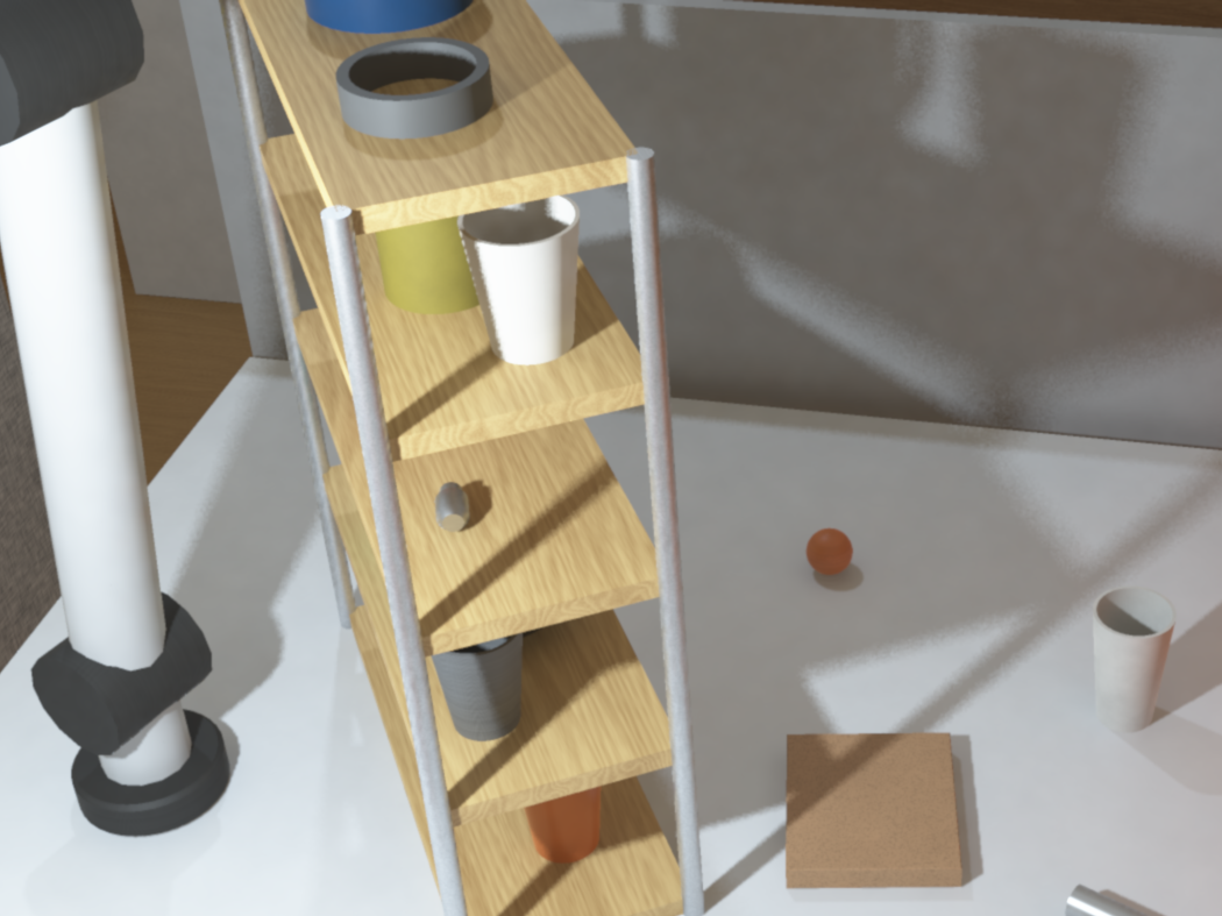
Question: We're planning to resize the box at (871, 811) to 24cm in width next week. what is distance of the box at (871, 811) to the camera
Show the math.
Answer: True size ≈ 13.2 cm
Edges: (786, 811), (956, 809)
Size in the image = √((956 − 786)² + (811 − 809)²) = 170 px
Focal length ≈ 2000 px
Distance = focal length × true size ÷ size in the image = 2000 × 13.2 ÷ 170 = 155.3 cm
